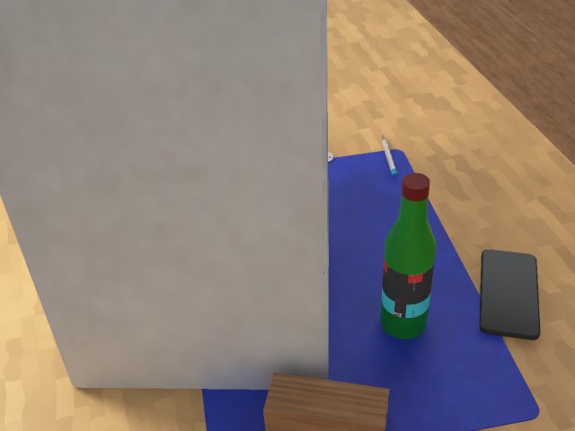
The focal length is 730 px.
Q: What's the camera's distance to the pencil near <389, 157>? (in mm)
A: 1219
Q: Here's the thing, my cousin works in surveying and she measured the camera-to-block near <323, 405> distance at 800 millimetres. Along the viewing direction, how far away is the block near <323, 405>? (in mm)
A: 800
